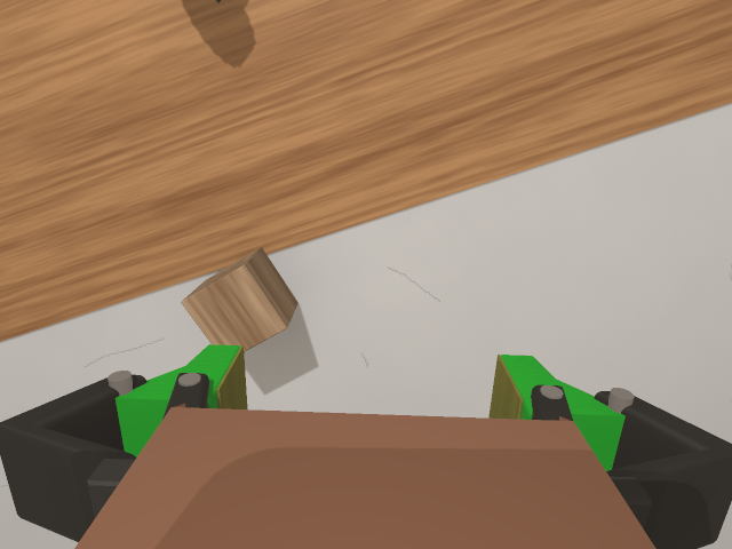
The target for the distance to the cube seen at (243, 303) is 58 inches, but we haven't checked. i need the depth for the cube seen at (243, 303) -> approx. 7.1 inches
